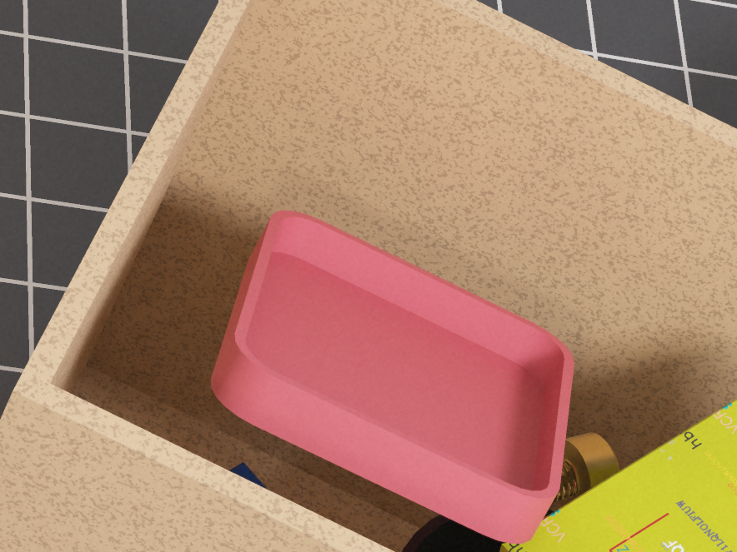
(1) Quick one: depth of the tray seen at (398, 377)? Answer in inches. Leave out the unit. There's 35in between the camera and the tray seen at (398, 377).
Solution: 35
